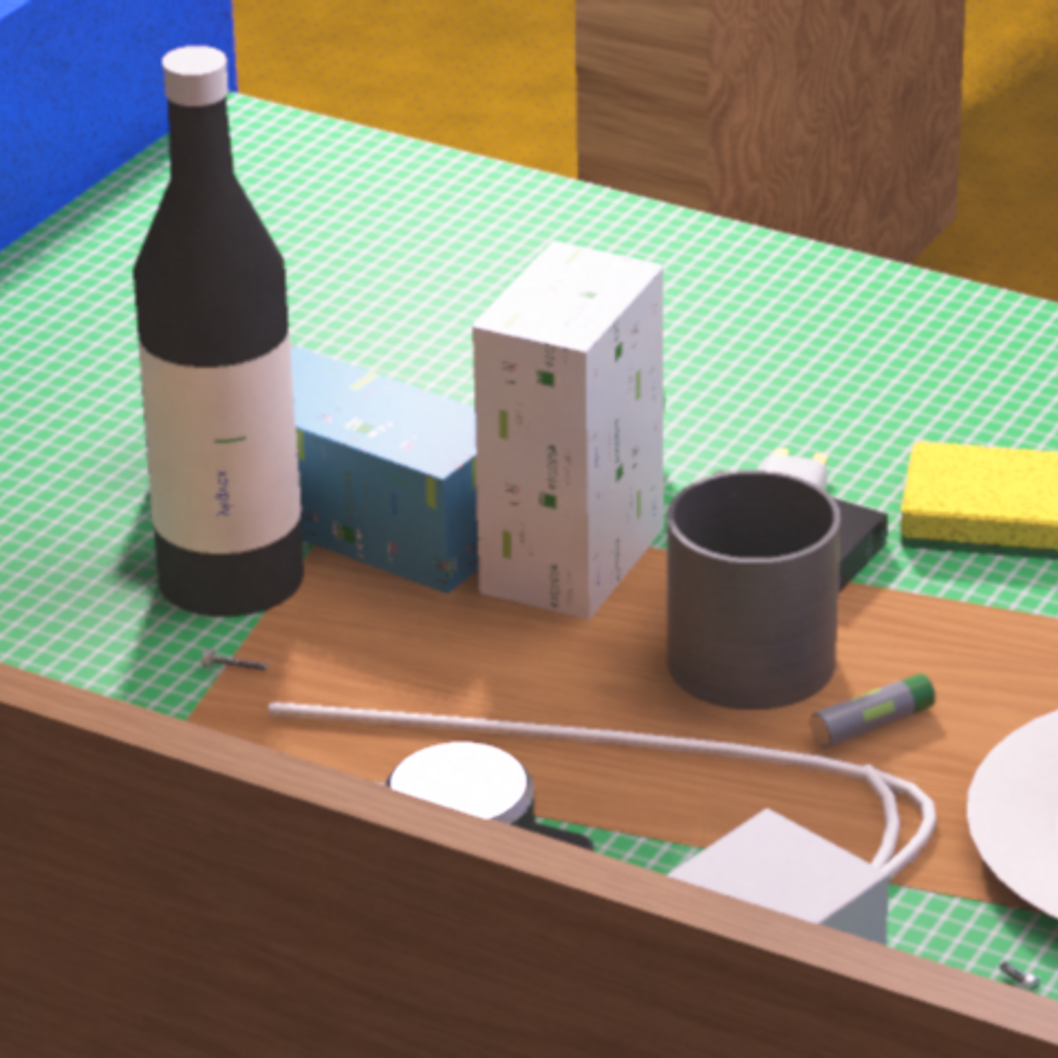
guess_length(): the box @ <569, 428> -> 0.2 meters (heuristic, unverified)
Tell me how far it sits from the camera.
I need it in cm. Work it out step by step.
Physical size ≈ 19.1 cm
Edge pixels: (567, 245), (567, 613)
Size in the image = 613 - 245 = 368 px
Focal length ≈ 3970 px
Depth = focal length · physical size / size in the image = 3970 · 19.1 / 368 = 206.1 cm
